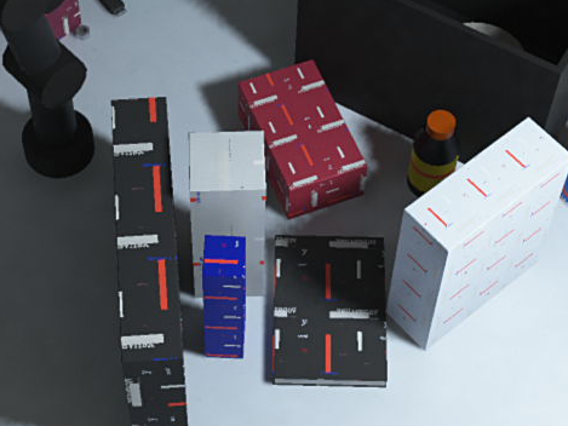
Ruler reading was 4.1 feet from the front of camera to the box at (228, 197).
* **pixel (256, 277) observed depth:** 4.5 feet
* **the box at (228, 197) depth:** 4.1 feet
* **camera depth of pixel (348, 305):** 4.5 feet
